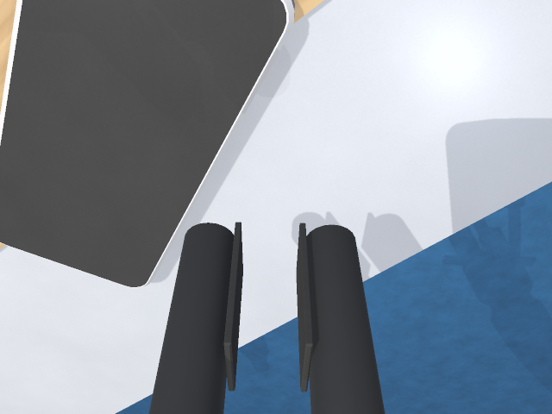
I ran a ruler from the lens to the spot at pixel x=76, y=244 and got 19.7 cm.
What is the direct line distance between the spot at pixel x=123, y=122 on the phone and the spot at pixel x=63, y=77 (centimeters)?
It comes to 2.2 cm.
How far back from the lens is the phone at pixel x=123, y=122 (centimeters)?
The depth is 15.6 cm.
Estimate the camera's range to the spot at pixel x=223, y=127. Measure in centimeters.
15.5 cm from the camera.
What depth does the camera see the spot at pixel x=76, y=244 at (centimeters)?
According to the information above, 19.7 cm.
